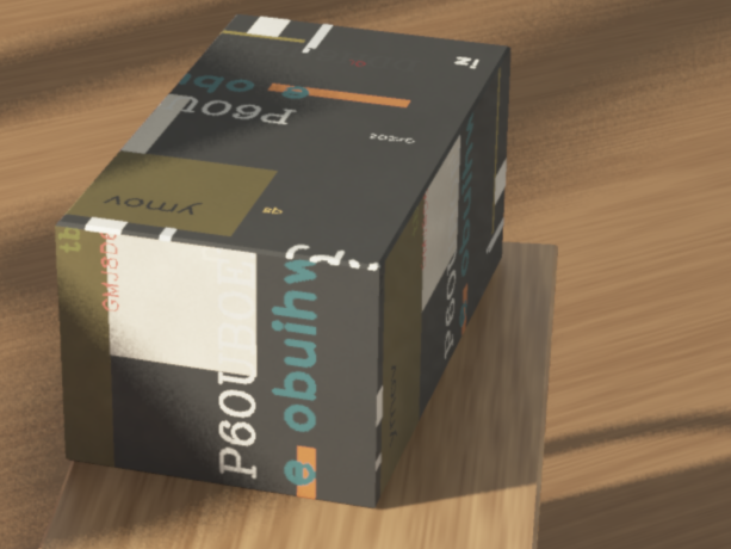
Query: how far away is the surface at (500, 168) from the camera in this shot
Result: 666 millimeters.
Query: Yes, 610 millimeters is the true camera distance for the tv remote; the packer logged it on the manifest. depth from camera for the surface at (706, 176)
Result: 1106 millimeters.
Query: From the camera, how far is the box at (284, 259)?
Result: 555 millimeters.
